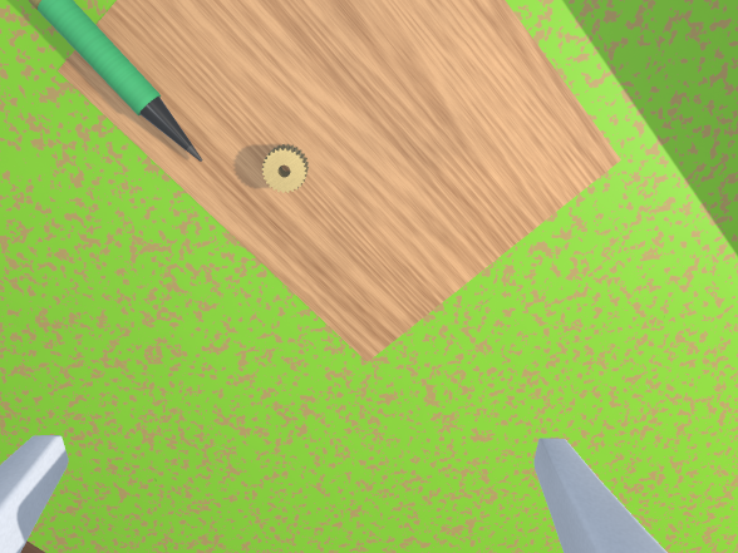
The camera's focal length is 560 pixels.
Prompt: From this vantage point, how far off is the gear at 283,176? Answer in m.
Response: Roughly 0.335 m from the viewpoint.

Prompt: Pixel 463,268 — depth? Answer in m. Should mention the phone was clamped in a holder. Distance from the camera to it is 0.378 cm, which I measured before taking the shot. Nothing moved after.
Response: Roughly 0.378 m. The 0.378 cm figure must have the wrong number or unit.

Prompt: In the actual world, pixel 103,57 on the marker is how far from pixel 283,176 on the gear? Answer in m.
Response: It comes to 0.116 m.

